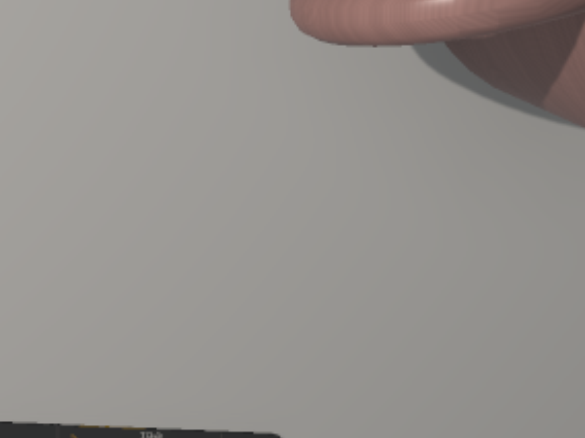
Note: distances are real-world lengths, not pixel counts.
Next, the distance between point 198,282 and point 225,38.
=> around 2.4 in
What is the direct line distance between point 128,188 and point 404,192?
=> around 2.7 in
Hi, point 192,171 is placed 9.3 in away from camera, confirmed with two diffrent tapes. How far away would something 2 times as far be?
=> 18.6 in
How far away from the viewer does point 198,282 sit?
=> around 9.6 in
